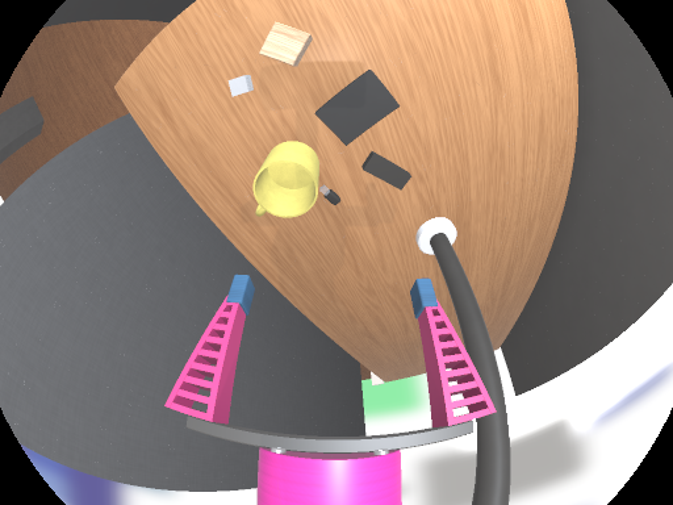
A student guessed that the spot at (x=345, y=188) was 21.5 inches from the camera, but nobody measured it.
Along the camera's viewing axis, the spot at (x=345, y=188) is 15.2 inches out.
